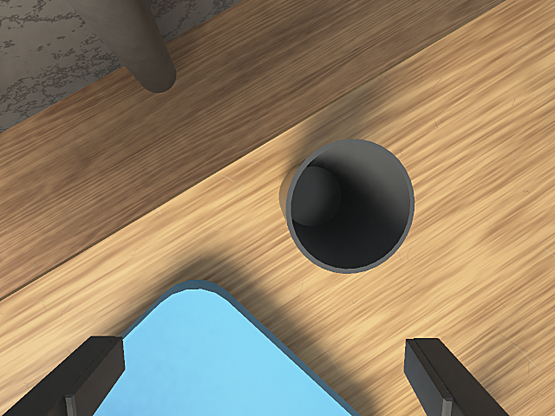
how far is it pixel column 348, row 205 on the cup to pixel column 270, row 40 approximately 71.1 centimeters
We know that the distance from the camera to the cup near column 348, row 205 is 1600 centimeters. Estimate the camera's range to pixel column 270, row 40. approximately 85.4 centimeters
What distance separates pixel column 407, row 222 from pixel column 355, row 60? approximately 79.7 centimeters
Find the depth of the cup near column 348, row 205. That 1600 centimeters doesn't fit this picture. I'd estimate 27.8 centimeters.
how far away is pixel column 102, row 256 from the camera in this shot approximately 26.7 centimeters
